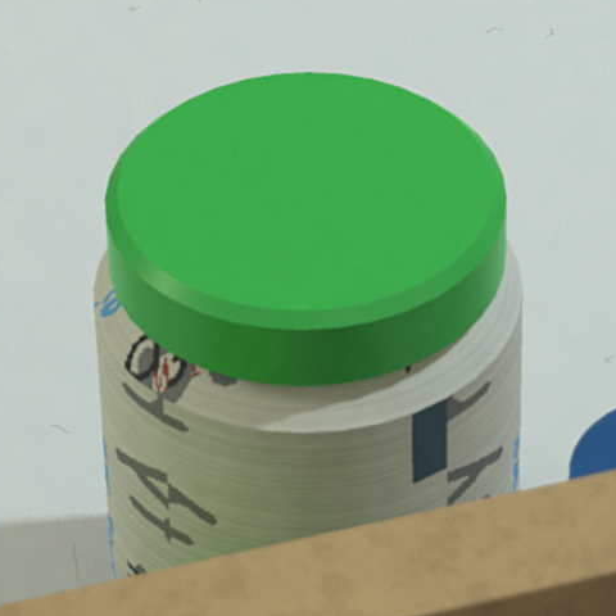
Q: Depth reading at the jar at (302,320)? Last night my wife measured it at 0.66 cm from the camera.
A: It looks closer to 0.663 m, so I'd double-check that 0.66 cm.
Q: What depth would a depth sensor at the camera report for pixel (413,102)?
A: 0.7 m
